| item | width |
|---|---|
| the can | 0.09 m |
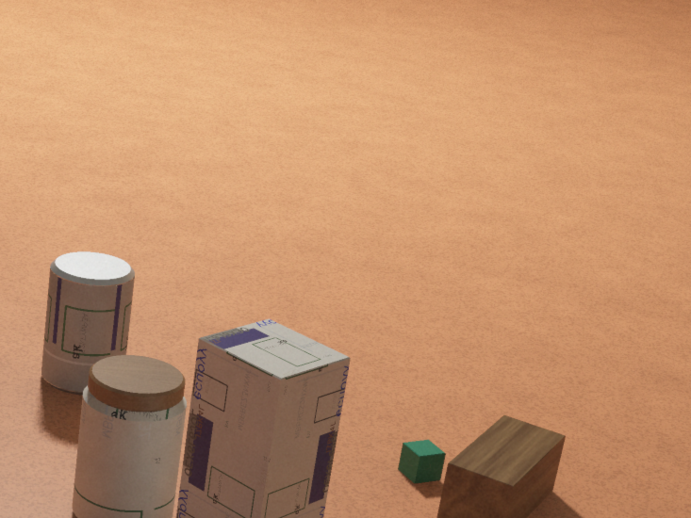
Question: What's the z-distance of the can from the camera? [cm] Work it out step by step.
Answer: Real size ≈ 9.0 cm (as stated)
Endpoints: (45, 319), (128, 327)
Size in pixels = √((128 − 45)² + (327 − 319)²) = 83 px
Focal length ≈ 1590 px
Distance from the camera = focal length × real size / size in pixels = 1590 × 9.0 / 83 = 172.4 cm
